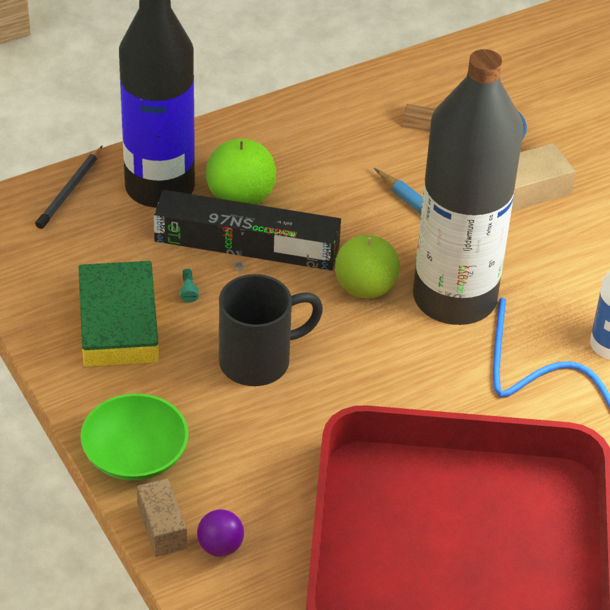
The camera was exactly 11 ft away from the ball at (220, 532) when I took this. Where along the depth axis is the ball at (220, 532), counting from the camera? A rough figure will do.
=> 11 ft.
